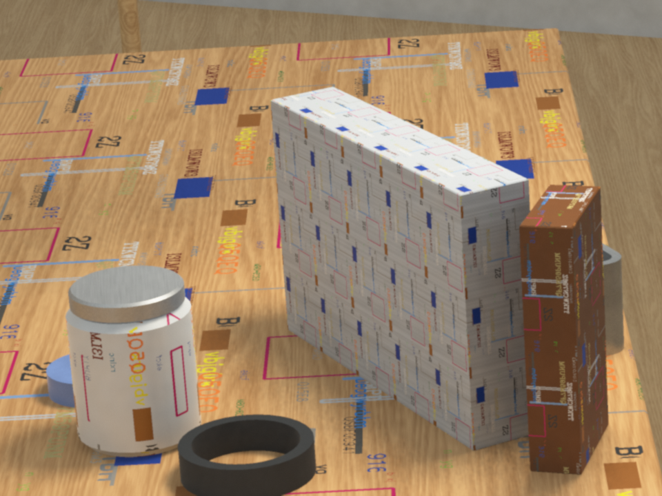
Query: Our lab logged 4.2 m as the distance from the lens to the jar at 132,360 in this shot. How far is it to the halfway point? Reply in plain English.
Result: That would be 2.1 m.
